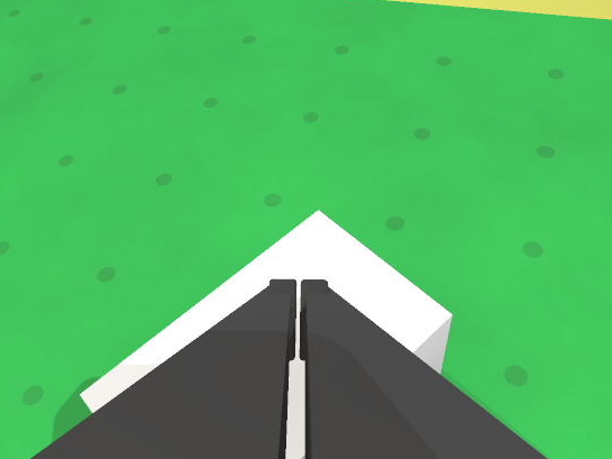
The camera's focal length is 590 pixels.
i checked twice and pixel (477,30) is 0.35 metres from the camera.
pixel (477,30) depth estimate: 0.35 metres
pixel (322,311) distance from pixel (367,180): 0.152 metres
